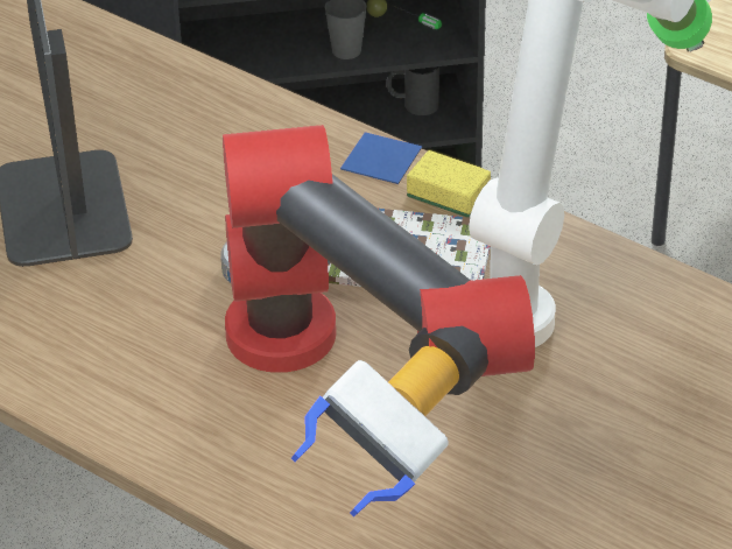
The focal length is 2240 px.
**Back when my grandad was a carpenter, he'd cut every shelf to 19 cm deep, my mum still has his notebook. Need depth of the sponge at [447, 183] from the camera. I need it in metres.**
3.06 metres.

